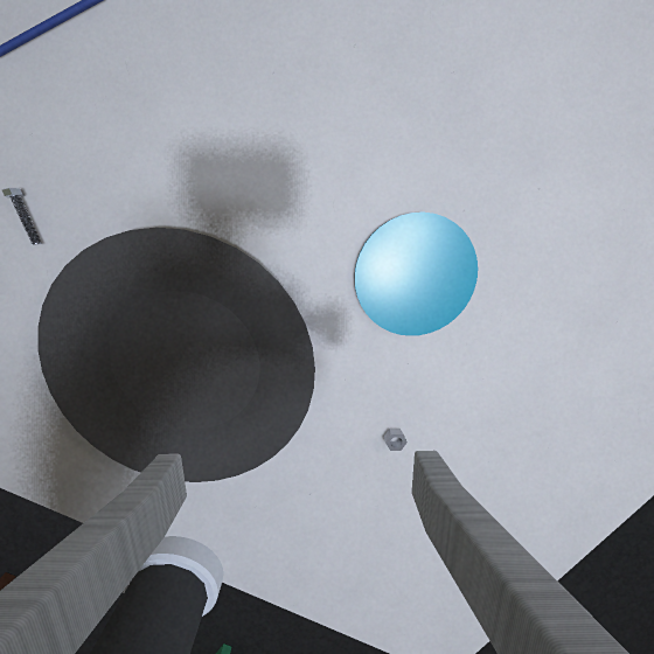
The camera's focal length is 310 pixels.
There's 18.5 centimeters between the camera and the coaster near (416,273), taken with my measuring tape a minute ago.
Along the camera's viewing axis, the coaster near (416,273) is 18.5 centimeters out.
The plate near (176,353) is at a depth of 19.8 centimeters.
